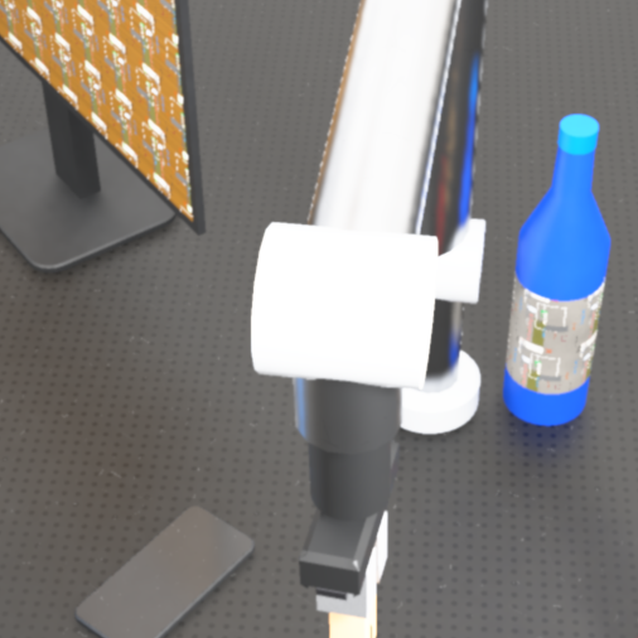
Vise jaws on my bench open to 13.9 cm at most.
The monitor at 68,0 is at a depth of 146.8 cm.
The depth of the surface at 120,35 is 140 cm.
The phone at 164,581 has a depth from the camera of 131 cm.
